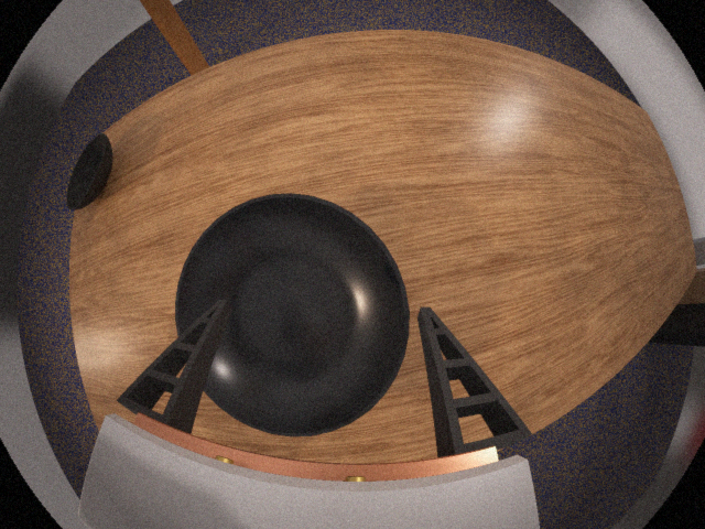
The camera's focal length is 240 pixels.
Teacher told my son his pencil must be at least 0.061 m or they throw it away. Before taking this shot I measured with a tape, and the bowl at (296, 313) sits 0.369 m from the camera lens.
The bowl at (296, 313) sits 0.369 m from the camera.
